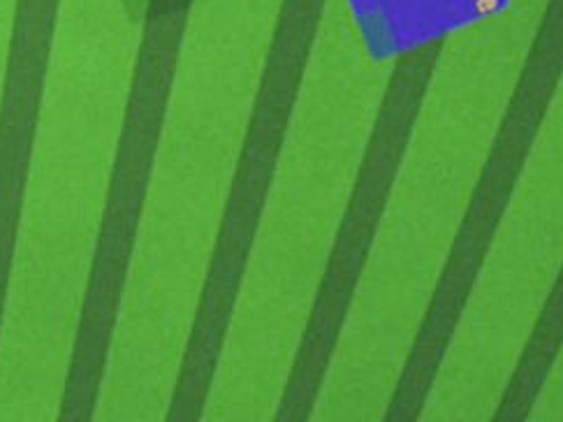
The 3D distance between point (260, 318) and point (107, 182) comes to 9.2 centimeters.
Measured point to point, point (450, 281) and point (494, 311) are 2.6 centimeters apart.
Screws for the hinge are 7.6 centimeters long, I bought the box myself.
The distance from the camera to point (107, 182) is 40.4 centimeters.
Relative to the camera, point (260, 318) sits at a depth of 44 centimeters.
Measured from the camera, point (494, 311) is 44.7 centimeters away.
